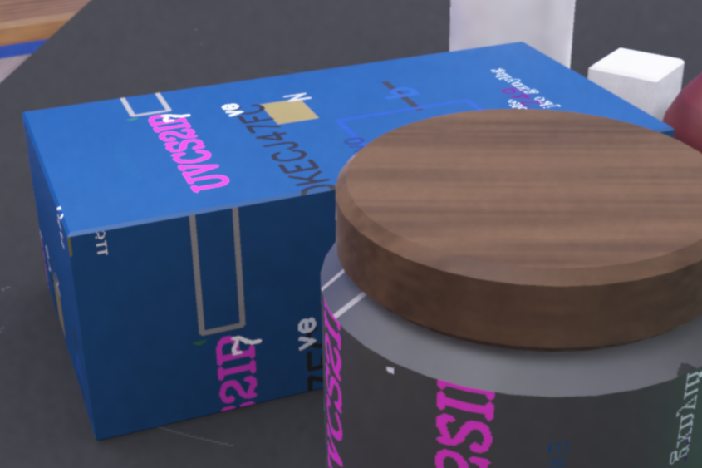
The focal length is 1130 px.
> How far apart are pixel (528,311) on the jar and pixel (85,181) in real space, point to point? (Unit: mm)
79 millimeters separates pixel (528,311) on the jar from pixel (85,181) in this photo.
79 millimeters
